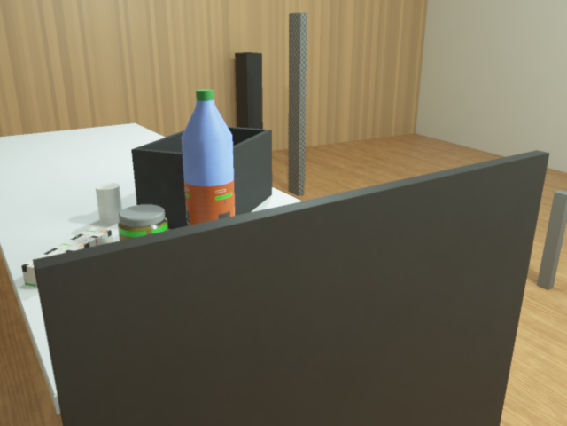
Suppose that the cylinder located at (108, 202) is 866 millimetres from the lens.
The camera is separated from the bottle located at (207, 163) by 671 millimetres.
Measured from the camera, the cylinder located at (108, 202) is 866 millimetres away.
